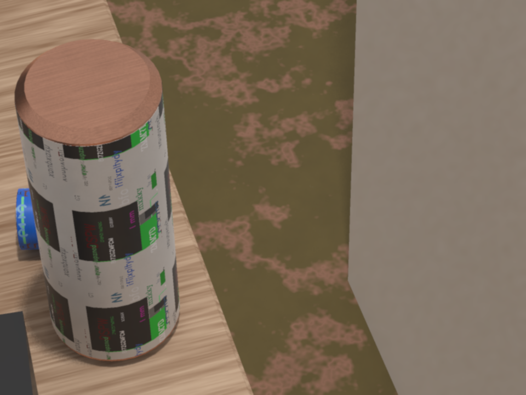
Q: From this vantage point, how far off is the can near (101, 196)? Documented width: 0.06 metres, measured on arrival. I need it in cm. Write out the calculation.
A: True size ≈ 6.0 cm (as stated)
Edge pixels: (32, 205), (170, 194)
Apparent size = √((170 − 32)² + (205 − 194)²) = 138 px
Focal length ≈ 1790 px
Depth = focal length × true size / apparent size = 1790 × 6.0 / 138 = 77.8 cm
